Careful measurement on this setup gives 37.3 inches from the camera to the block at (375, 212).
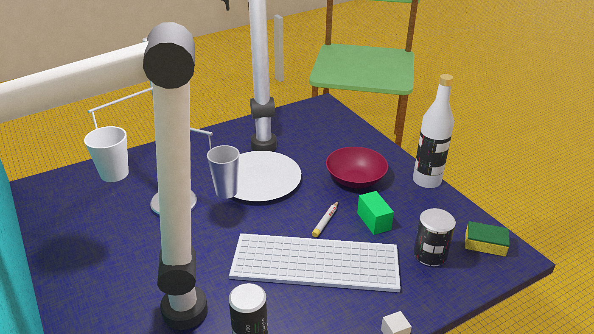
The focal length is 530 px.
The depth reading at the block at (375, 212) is 37.3 inches.
